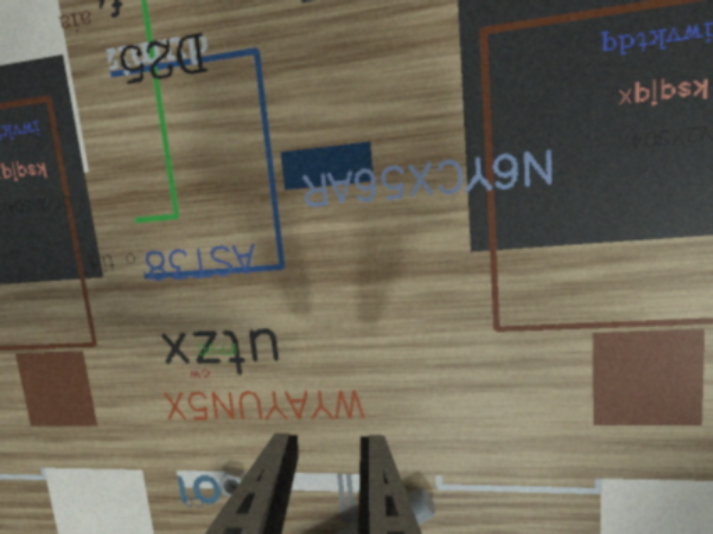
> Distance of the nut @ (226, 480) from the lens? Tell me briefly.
That's 0.17 m.
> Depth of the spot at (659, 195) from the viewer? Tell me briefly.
Close to 0.131 m.
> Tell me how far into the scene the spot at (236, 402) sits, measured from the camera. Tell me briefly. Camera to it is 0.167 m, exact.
0.167 m from the camera.
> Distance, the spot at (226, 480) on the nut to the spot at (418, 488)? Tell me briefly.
It comes to 0.077 m.
